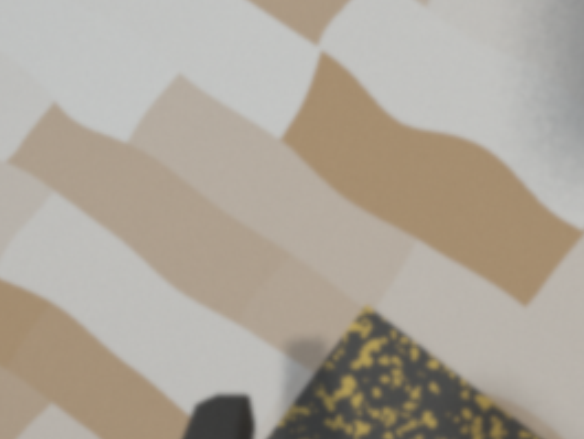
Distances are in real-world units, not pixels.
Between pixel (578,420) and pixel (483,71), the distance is 50mm.
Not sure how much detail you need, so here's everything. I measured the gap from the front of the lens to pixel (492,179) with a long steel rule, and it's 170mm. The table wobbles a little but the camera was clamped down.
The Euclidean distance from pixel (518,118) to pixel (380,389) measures 43mm.
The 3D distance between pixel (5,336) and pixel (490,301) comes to 71mm.
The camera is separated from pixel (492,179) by 170mm.
